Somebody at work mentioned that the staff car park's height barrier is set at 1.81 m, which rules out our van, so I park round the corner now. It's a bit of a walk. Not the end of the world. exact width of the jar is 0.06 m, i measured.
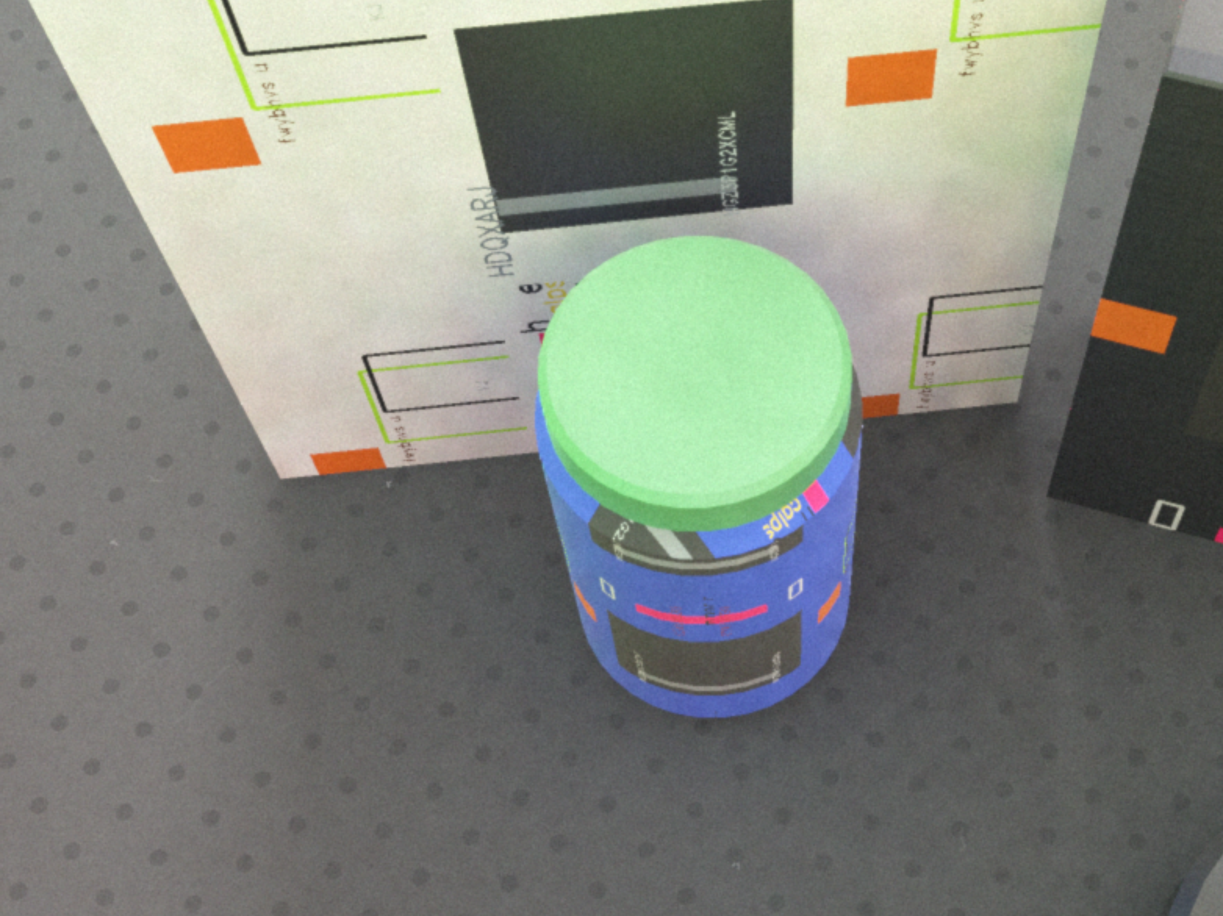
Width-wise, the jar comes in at 0.06 m.
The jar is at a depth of 0.35 m.
